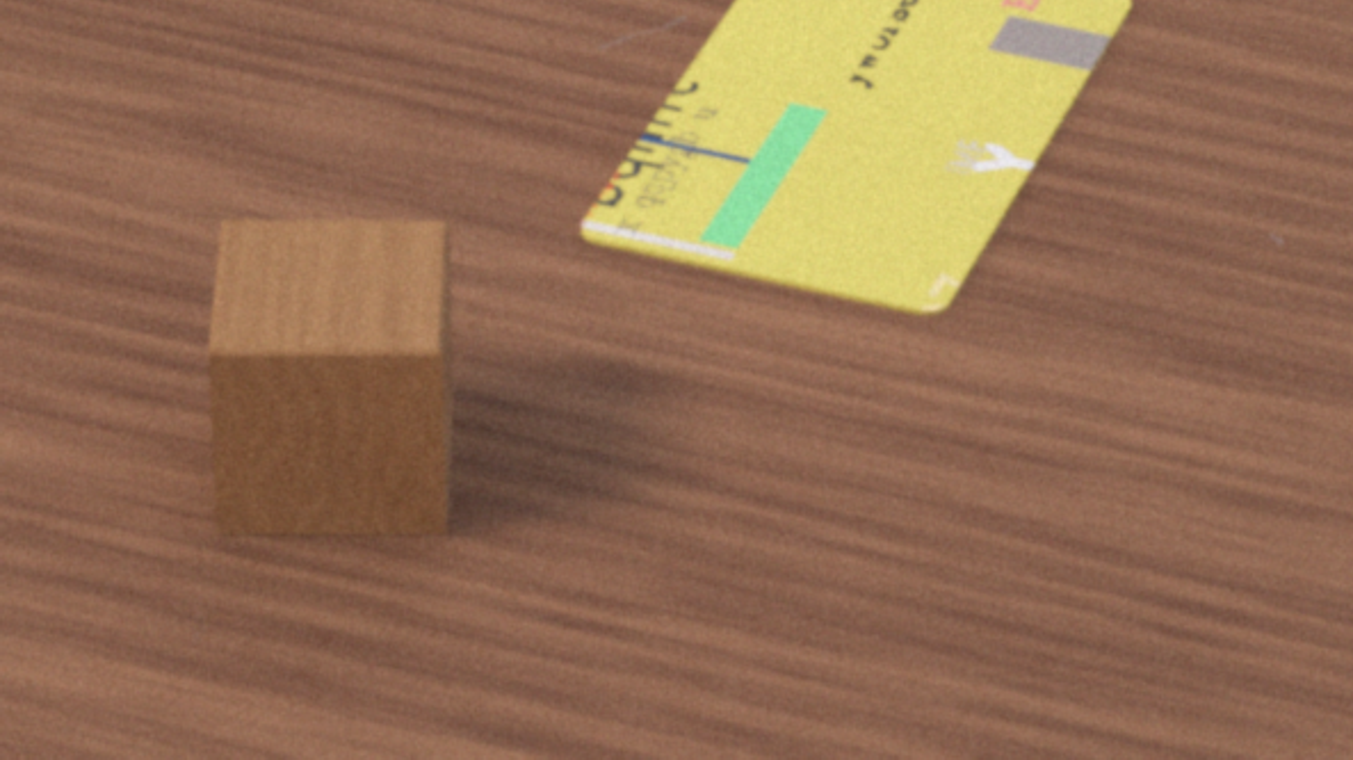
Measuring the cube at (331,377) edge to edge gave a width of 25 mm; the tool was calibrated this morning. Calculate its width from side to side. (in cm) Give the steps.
True size = 2.5 cm, as given
Answer: 2.5 cm
